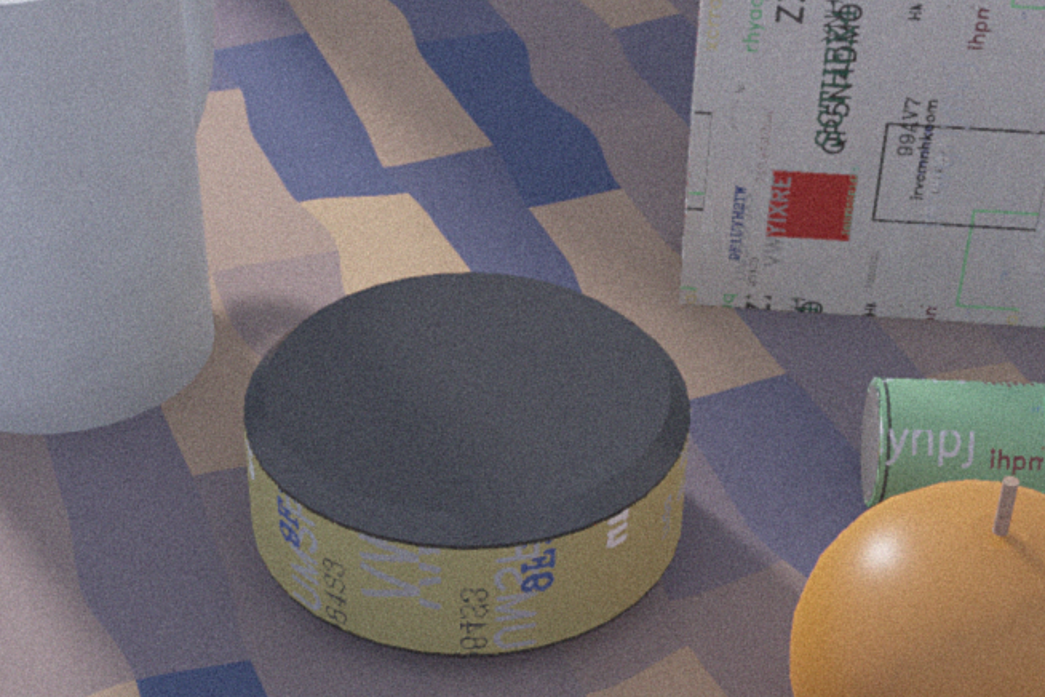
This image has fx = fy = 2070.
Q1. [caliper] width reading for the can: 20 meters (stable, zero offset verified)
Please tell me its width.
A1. That 20 meters doesn't fit this picture. I'd estimate 0.081 meters.

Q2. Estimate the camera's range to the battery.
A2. approx. 0.403 meters

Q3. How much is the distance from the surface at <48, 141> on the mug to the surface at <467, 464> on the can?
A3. approx. 0.103 meters

